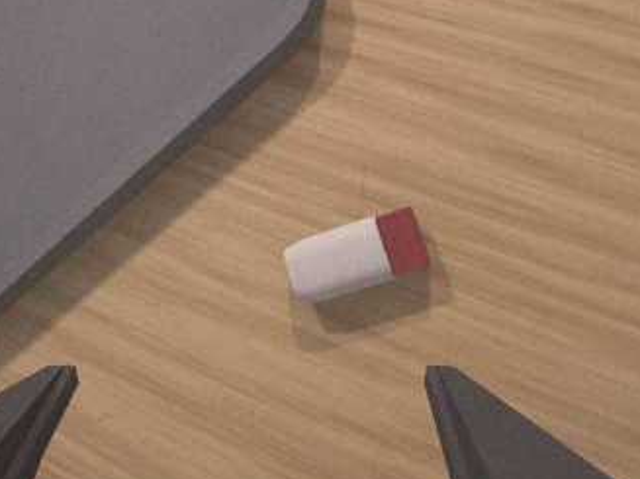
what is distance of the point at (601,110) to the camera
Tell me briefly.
It's roughly 172 millimetres from the lens.
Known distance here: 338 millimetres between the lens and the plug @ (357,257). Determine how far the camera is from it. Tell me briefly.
The camera is 338 millimetres from the plug @ (357,257).
